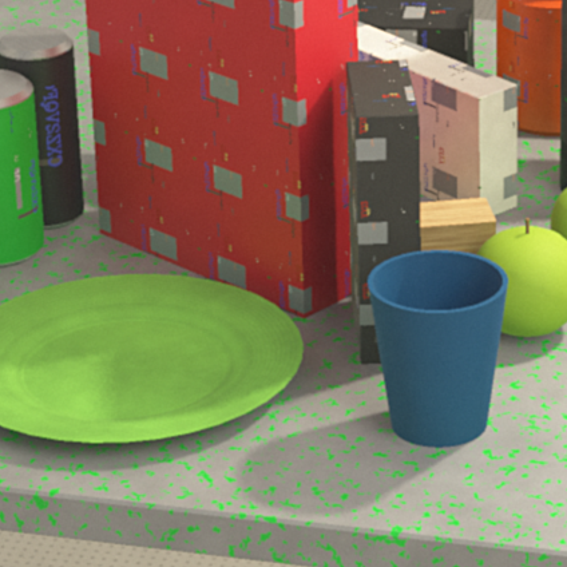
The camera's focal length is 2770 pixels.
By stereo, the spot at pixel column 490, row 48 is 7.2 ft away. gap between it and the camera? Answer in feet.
7.2

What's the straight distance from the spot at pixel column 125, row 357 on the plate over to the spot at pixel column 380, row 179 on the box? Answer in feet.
0.7

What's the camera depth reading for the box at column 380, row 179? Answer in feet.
5.5

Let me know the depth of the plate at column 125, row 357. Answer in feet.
5.7

